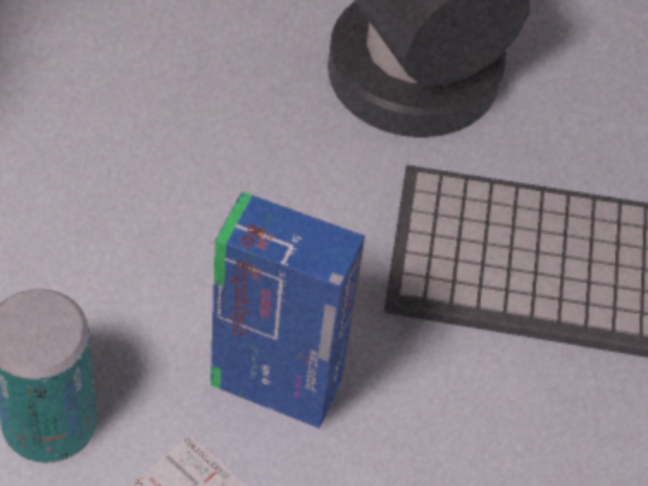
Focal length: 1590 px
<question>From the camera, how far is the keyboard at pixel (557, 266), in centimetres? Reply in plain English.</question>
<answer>Around 115.1 cm.</answer>
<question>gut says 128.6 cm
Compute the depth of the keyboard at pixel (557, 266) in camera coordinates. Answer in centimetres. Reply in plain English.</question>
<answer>Around 115.1 cm.</answer>
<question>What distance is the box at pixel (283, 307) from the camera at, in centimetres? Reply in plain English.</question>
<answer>Maybe 99.5 cm.</answer>
